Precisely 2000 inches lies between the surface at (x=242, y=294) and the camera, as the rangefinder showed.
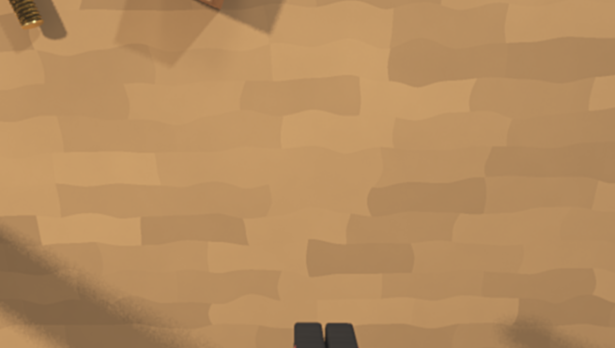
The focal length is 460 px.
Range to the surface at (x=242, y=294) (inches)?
It looks closer to 11.4 inches, so I'd double-check that 2000 inches.
